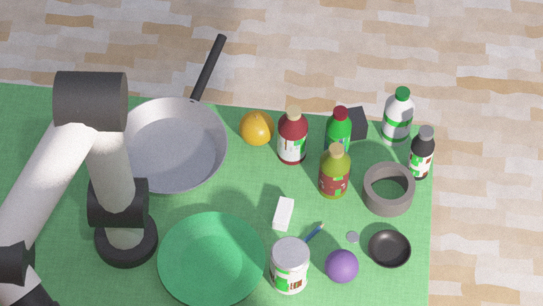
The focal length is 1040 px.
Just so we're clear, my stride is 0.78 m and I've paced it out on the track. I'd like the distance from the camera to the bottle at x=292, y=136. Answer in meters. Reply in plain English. The bottle at x=292, y=136 sits about 2.08 m away.
